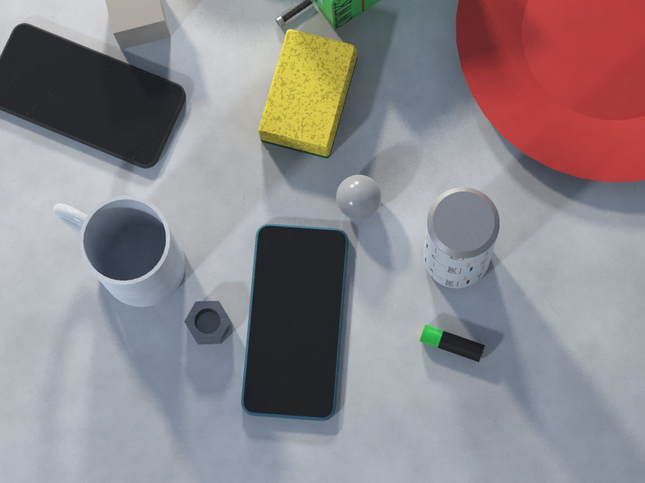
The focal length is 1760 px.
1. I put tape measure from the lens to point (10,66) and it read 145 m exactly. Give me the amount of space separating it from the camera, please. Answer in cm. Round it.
145 m can't be right. It looks like about 145 cm.
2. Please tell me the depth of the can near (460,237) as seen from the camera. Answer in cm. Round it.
128 cm
